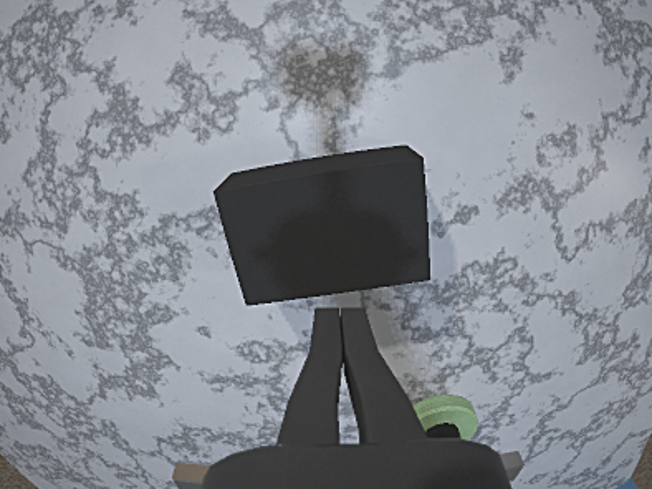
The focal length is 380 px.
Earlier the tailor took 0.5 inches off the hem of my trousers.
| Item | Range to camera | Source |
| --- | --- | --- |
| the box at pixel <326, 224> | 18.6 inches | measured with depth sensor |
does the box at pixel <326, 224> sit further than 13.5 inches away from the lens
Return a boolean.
True
